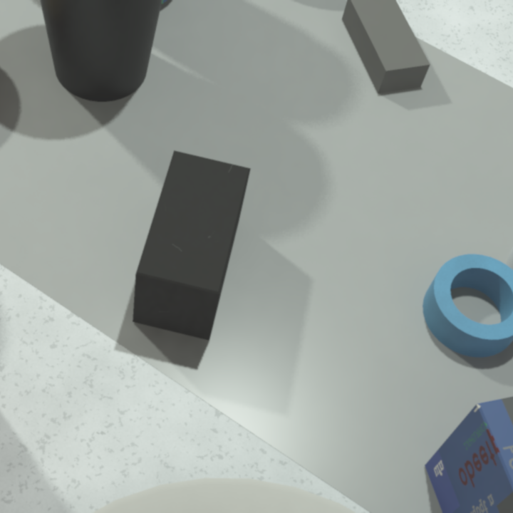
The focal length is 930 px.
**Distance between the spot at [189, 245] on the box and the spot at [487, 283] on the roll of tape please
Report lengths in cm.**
15.9 cm

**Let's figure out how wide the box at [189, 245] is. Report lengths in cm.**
3.9 cm

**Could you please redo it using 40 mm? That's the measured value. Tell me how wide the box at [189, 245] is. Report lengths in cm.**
4 cm

